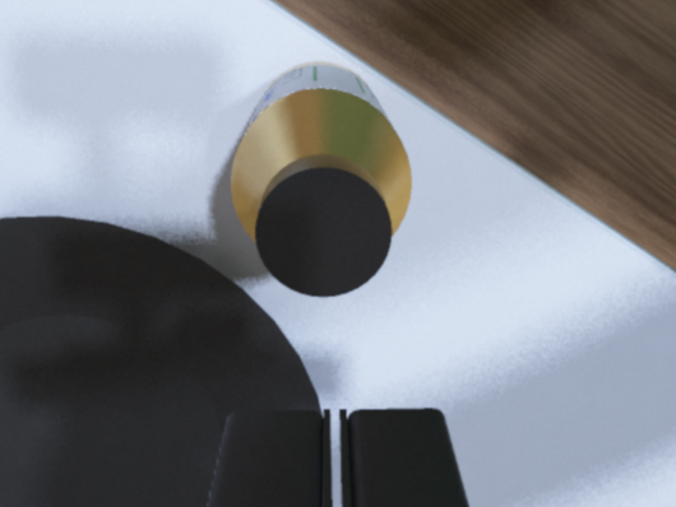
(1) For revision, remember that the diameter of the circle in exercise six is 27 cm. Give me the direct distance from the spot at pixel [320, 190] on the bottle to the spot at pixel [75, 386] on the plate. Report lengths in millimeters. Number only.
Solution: 211
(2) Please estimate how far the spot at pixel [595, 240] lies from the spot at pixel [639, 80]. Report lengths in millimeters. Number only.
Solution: 775
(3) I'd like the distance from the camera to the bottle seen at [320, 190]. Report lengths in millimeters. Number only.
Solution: 157
